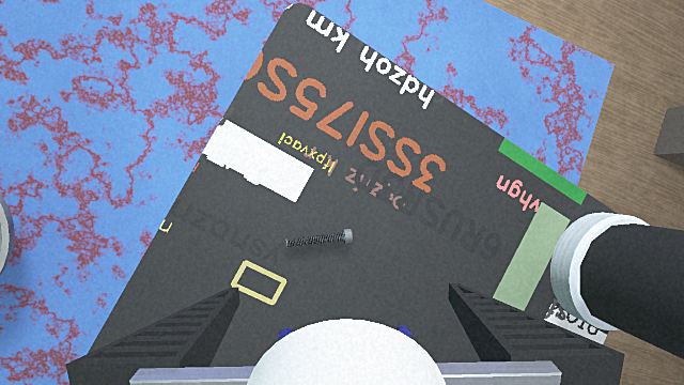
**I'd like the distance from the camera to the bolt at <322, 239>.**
8.3 inches

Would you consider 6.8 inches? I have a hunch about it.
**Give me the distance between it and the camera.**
8.3 inches

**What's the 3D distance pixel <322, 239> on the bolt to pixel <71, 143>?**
6.3 inches

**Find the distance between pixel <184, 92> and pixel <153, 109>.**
0.8 inches

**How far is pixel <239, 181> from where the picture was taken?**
8.1 inches

